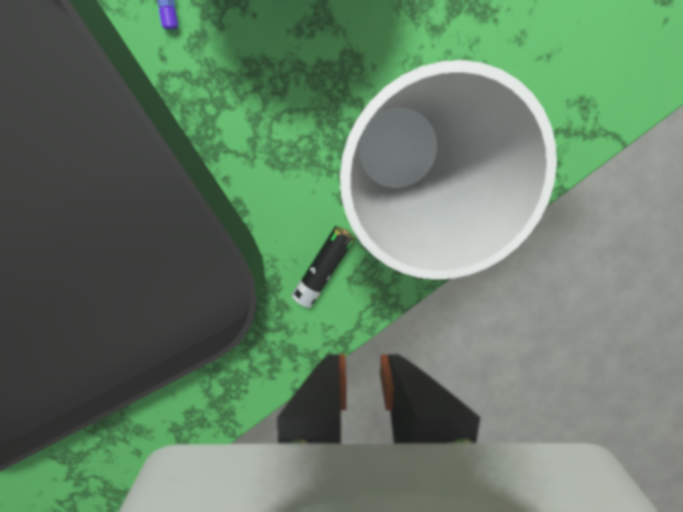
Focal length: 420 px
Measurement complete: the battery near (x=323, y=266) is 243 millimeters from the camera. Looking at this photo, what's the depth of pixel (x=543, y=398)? 1226 millimeters.
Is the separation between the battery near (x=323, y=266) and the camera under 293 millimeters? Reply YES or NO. YES
